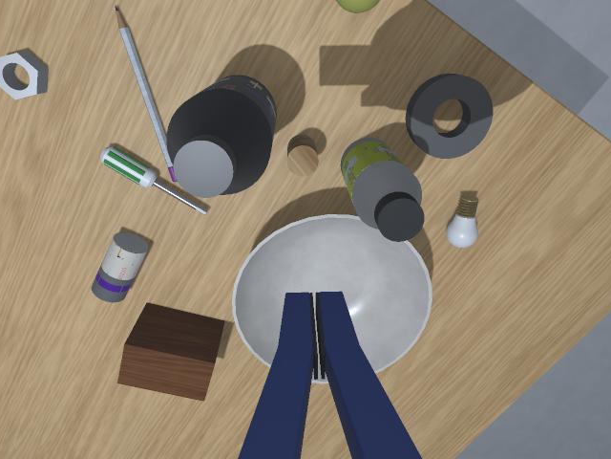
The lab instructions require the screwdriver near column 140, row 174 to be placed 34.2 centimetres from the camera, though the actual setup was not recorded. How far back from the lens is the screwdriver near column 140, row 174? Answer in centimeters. approx. 37.8 centimetres
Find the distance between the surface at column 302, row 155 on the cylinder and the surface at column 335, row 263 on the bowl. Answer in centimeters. approx. 13.1 centimetres
